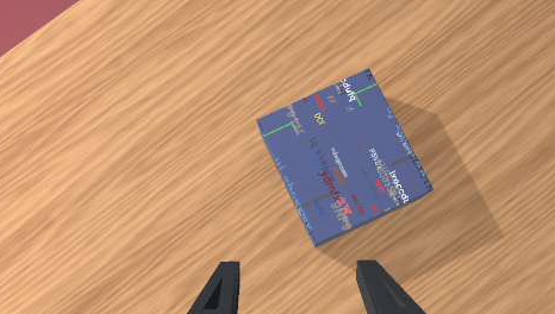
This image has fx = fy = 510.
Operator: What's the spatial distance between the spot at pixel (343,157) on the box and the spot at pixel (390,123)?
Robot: 0.048 meters
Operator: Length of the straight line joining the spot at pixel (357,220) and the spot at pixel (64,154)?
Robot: 0.279 meters
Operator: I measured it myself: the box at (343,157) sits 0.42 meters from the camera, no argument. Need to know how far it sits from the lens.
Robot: 0.42 meters
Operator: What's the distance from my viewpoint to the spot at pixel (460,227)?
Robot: 0.448 meters
